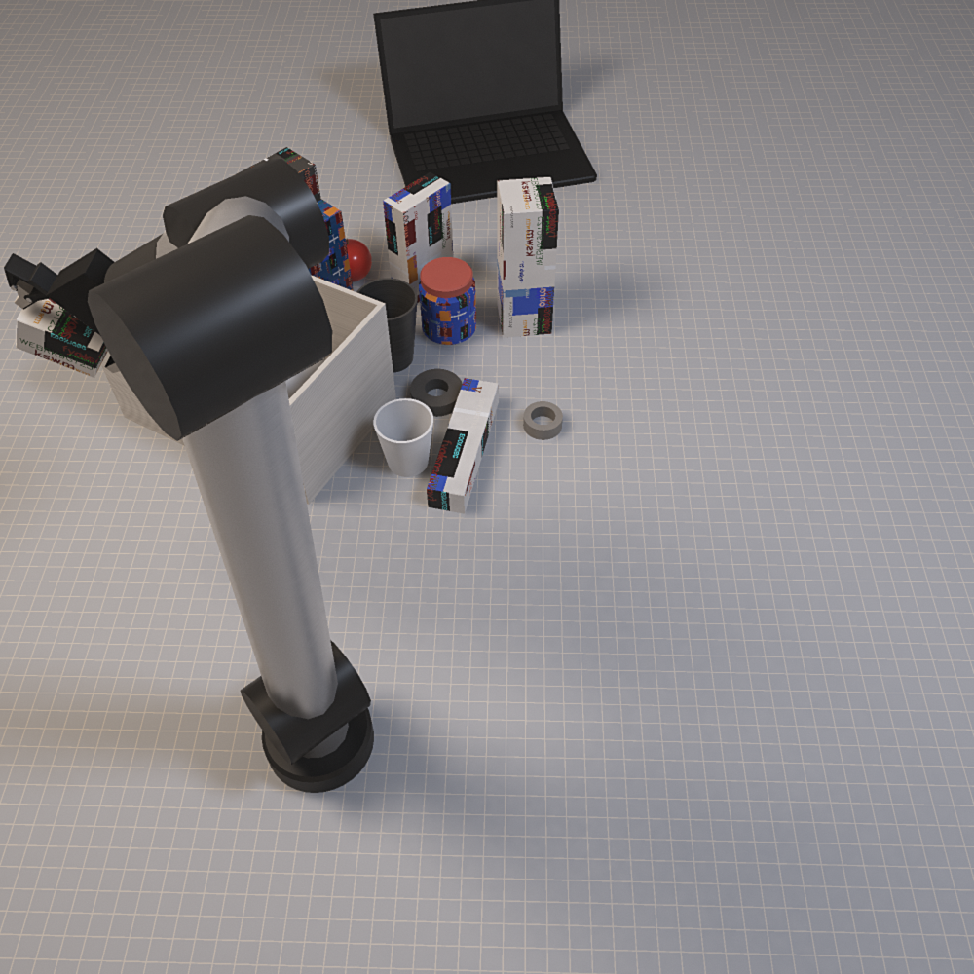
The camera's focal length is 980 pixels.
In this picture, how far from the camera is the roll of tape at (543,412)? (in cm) It's about 129 cm away.
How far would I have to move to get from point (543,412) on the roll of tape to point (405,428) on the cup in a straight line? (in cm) 18 cm
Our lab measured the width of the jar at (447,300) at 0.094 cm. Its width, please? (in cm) I think there's been a mix-up: it looks like 7 cm, not 0.094 cm.
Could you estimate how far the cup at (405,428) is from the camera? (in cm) It's roughly 124 cm from the lens.
